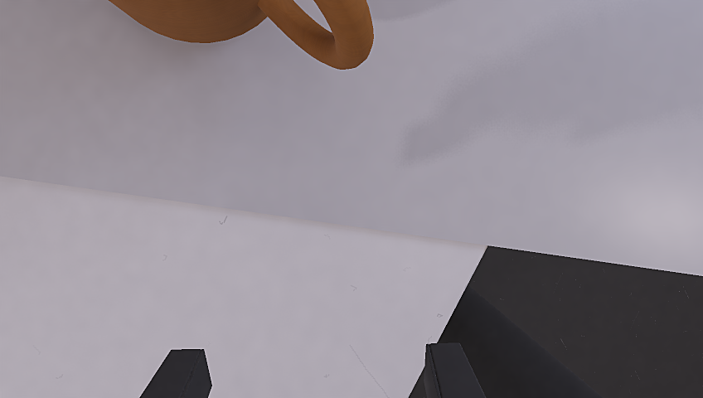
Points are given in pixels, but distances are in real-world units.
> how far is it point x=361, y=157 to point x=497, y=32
around 0.08 meters
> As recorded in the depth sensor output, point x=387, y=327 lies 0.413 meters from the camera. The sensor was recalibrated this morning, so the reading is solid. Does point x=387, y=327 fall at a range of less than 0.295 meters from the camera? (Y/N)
N
